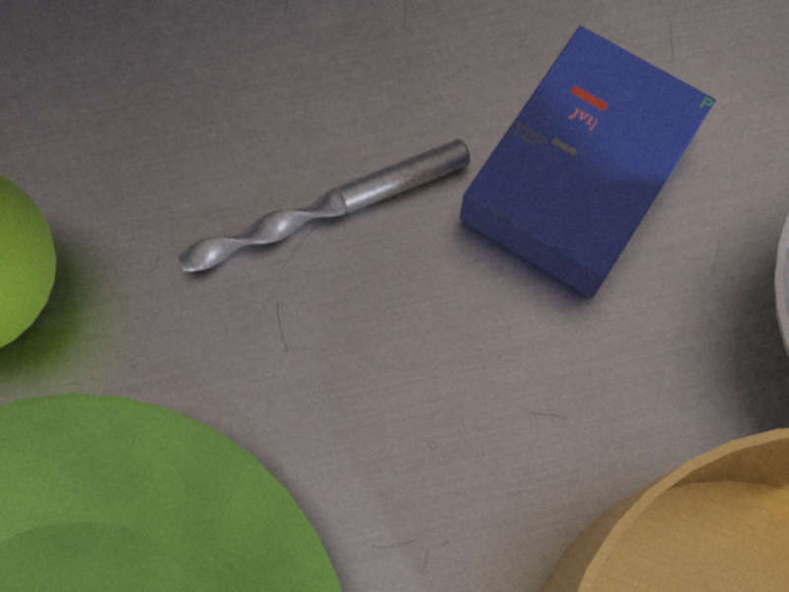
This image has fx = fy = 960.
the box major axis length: 97 mm
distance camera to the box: 388 mm
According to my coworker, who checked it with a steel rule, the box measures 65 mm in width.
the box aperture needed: 65 mm
